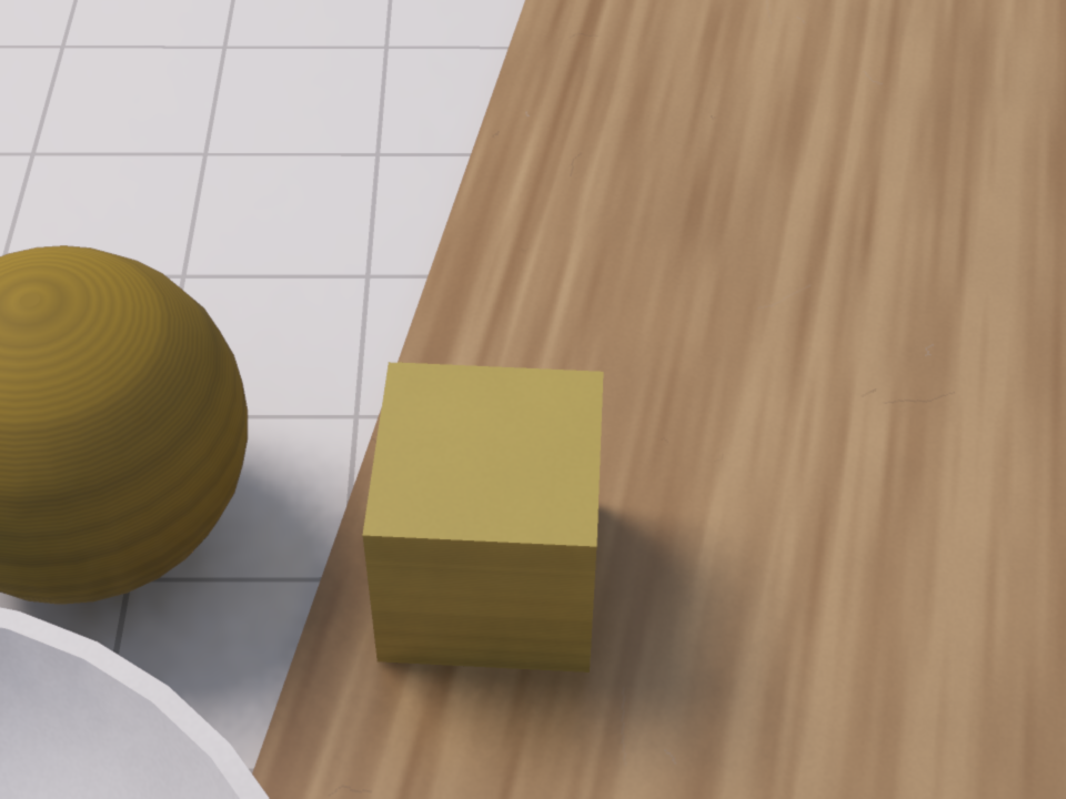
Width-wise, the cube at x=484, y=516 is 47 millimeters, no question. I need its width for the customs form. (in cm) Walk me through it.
True size = 4.7 cm (given)
Answer: 4.7 cm
